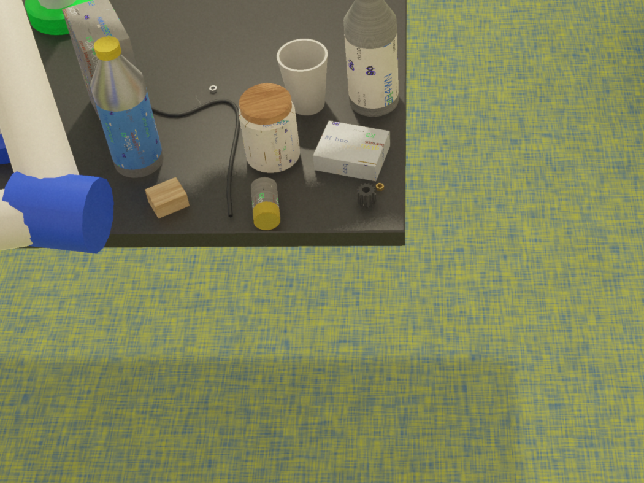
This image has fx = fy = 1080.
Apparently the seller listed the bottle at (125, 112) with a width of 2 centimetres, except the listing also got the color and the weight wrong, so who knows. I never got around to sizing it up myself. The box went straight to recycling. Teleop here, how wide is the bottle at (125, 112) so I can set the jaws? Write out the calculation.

Depth: about 134.4 cm
Edges: (98, 114), (148, 99)
Size in the image = sqrt((148 - 98)^2 + (114 - 99)^2) = 52 px
Physical size = depth * size in the image / focal length = 134.4 * 52 / 1080 = 6.5 cm
